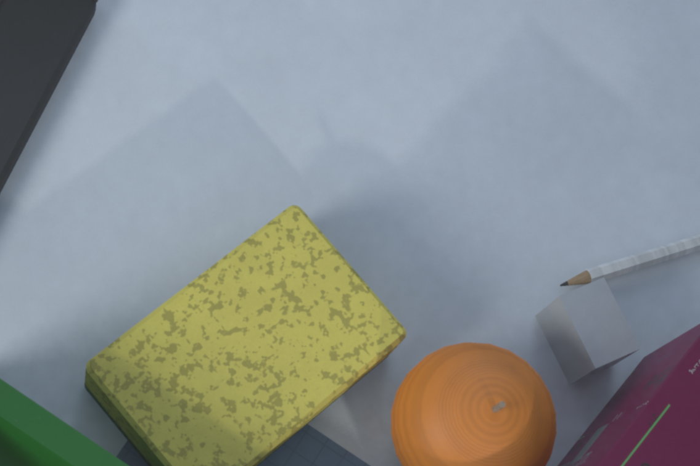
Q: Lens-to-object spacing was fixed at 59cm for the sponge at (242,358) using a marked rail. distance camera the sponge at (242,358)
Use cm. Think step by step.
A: Depth = 59.0 cm (your figure)
No estimate is needed, so the answer is 59.0 cm.
